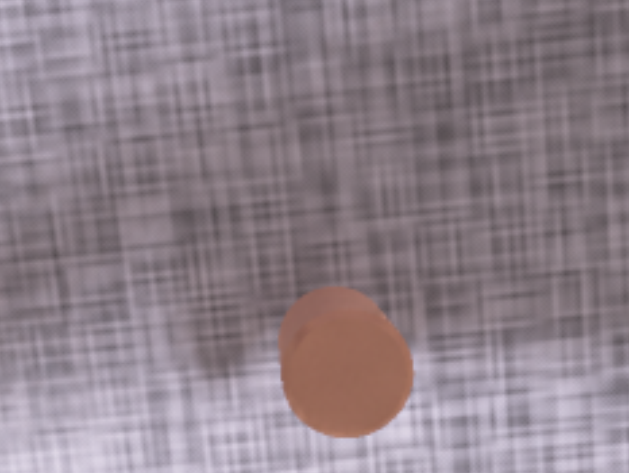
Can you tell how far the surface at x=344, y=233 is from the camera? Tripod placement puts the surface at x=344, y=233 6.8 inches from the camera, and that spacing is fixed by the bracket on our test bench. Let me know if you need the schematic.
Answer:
6.8 inches
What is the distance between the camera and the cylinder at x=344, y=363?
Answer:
5.6 inches
